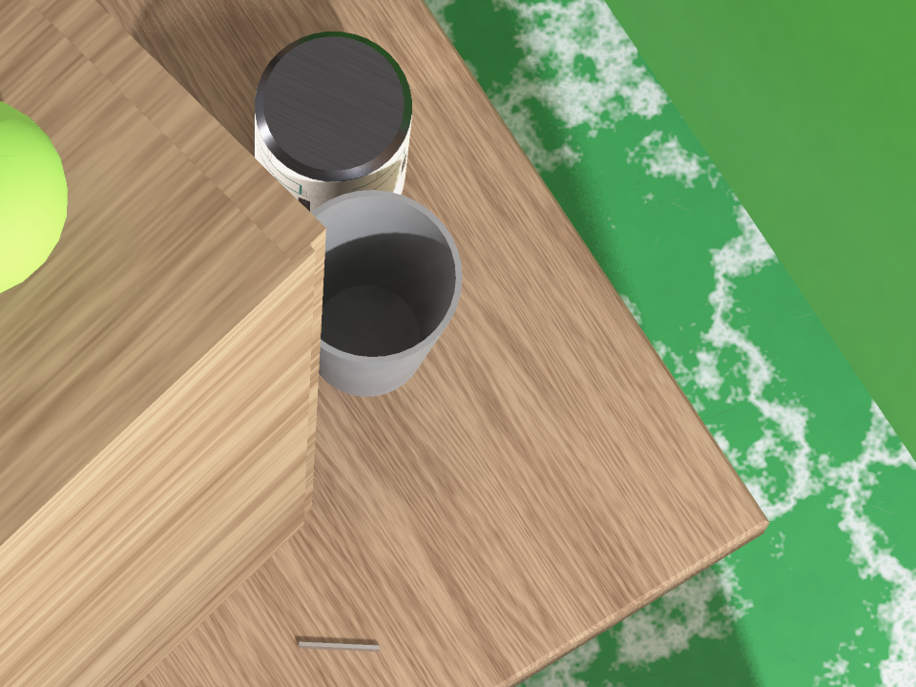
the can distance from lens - 1.89 m
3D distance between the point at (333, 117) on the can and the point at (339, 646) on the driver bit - 0.25 m
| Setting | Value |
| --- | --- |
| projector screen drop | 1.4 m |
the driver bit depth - 1.94 m
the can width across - 0.07 m
